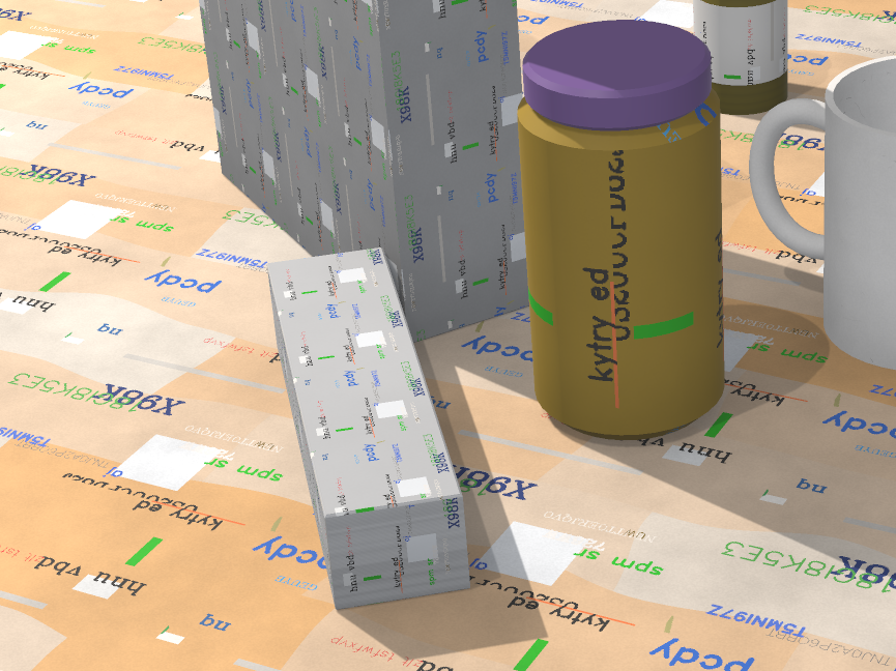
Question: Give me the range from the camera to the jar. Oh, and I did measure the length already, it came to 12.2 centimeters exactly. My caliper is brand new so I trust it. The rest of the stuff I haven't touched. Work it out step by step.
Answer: True size ≈ 12.2 cm (from the question)
Endpoints: (614, 19), (632, 440)
Size in the image = sqrt((632 - 614)^2 + (440 - 19)^2) = 421 px
Focal length ≈ 2430 px
Distance = focal length * true size / size in the image = 2430 * 12.2 / 421 = 70.4 cm
